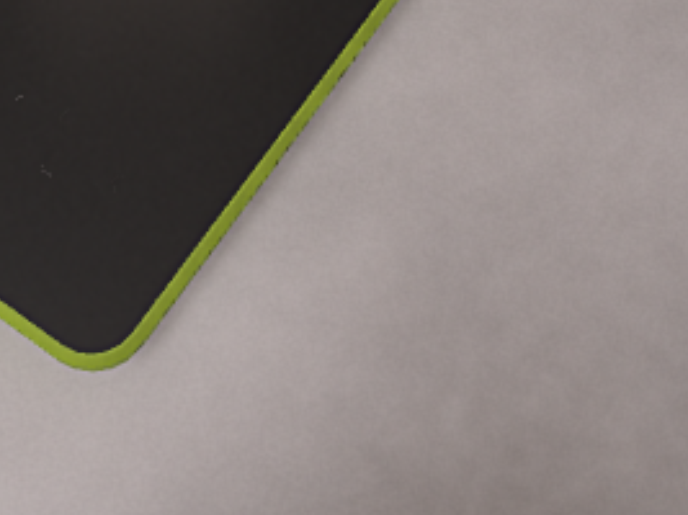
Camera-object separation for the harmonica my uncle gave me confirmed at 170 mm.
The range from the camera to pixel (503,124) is 227 mm.
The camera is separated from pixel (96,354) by 200 mm.
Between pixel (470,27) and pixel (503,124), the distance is 20 mm.
